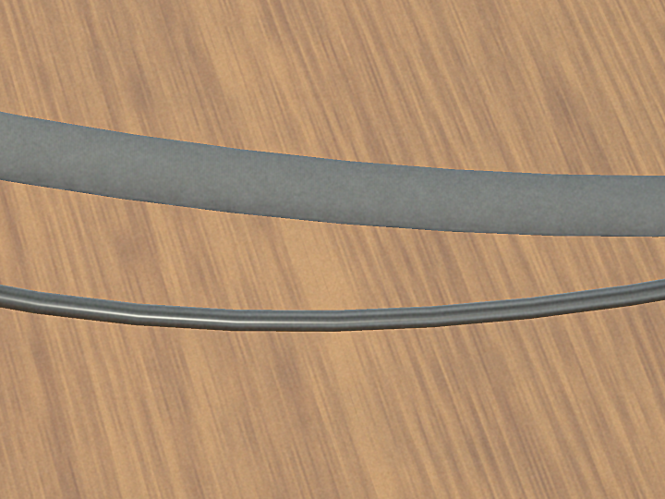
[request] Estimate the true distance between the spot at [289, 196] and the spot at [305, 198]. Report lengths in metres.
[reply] ~0.003 m
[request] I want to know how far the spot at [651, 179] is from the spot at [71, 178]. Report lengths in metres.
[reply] ~0.127 m
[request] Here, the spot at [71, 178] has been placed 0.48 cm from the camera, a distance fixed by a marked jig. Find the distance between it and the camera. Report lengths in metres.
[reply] 0.48 cm can't be right. It looks like about 0.476 m.
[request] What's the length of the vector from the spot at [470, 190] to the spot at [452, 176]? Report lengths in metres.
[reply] ~0.005 m
